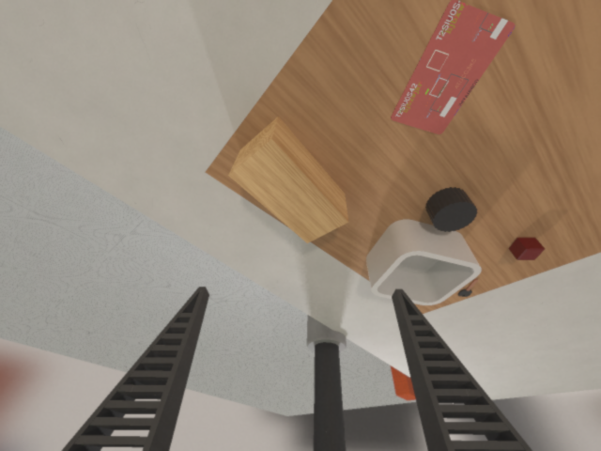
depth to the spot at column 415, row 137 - 242 mm.
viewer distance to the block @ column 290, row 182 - 227 mm.
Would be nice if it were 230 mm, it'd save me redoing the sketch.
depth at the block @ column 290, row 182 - 227 mm.
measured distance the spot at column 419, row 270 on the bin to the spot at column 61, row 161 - 481 mm.
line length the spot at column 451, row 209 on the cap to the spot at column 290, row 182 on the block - 177 mm.
